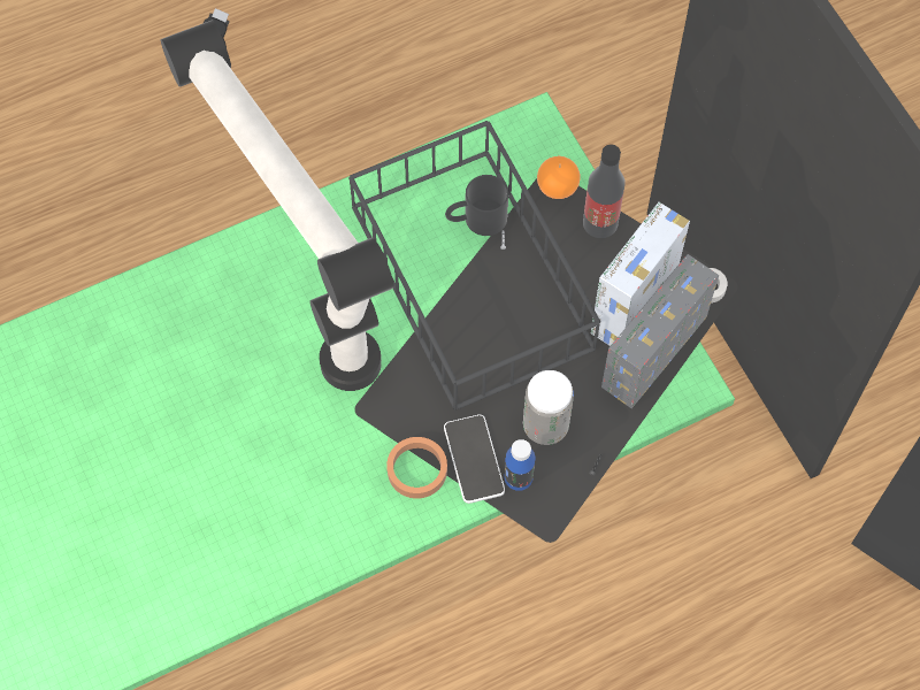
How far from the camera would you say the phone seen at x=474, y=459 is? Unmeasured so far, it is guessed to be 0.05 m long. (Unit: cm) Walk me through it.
Real size ≈ 13.8 cm
Edge pixels: (463, 419), (485, 498)
Size in the image = sqrt((485 - 463)^2 + (498 - 419)^2) = 82 px
Focal length ≈ 1770 px
Depth = focal length * real size / size in the image = 1770 * 13.8 / 82 = 297.9 cm
